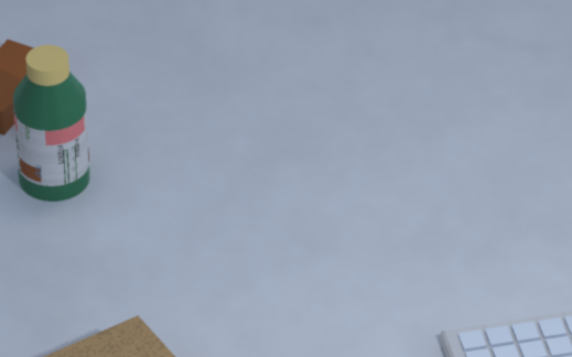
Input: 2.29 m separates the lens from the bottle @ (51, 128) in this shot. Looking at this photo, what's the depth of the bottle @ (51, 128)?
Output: 2.29 m.
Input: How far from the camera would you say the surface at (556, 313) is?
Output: 2.23 m.
